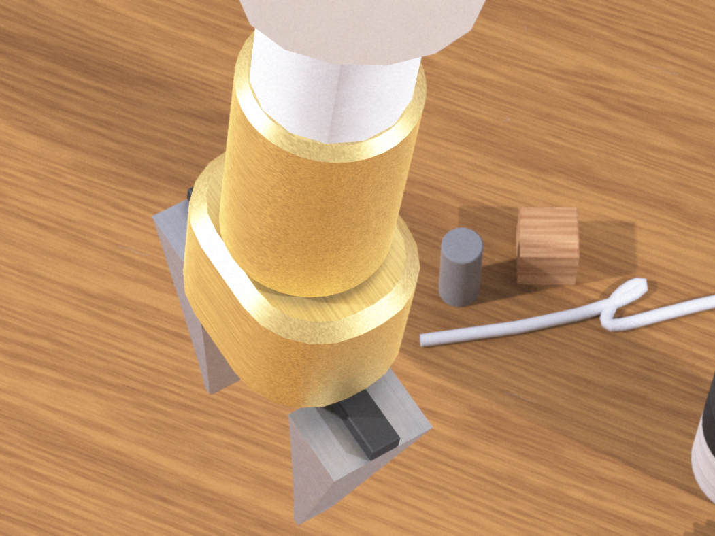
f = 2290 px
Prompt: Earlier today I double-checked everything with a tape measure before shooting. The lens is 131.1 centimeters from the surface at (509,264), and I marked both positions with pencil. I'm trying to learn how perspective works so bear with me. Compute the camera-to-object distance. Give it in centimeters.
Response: 131.1 centimeters.

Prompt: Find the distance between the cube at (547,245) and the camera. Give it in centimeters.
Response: 127.9 centimeters.

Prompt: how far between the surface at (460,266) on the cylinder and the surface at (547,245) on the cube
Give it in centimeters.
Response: 5.6 centimeters.

